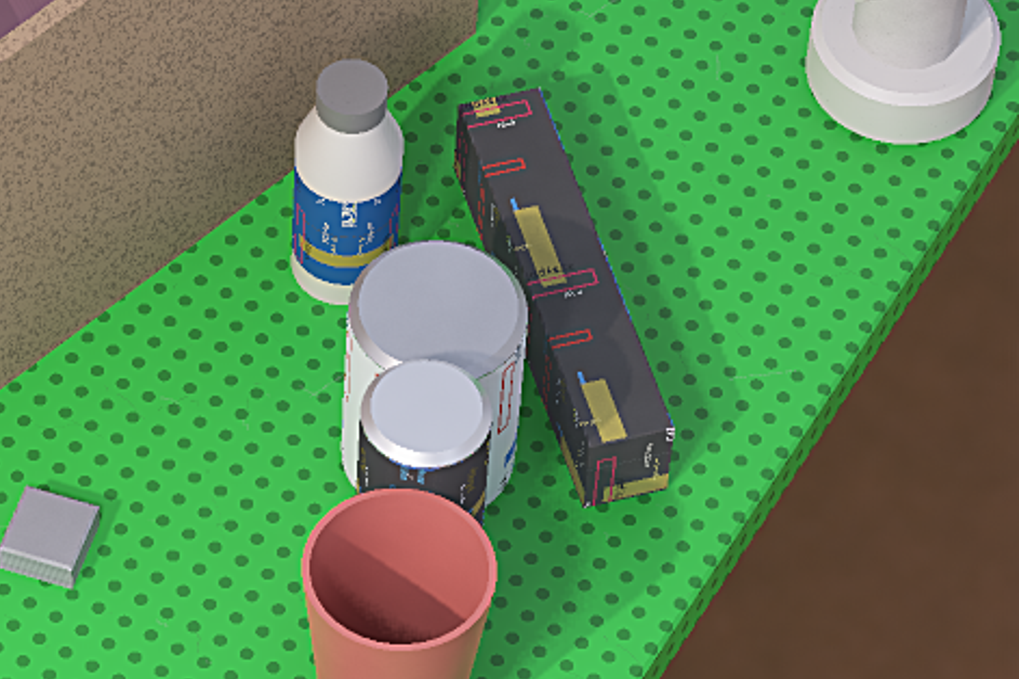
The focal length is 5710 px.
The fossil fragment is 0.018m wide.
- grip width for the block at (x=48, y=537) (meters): 0.03
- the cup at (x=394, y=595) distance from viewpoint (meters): 2.34
